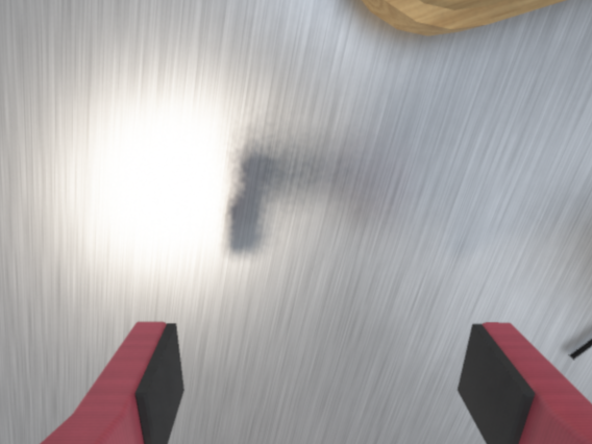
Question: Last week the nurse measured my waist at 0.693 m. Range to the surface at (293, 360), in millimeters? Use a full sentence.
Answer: In camera coordinates, the surface at (293, 360) has a depth of 157 mm.

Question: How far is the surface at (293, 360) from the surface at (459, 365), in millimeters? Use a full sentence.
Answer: Measured point to point, the surface at (293, 360) and the surface at (459, 365) are 69 mm apart.

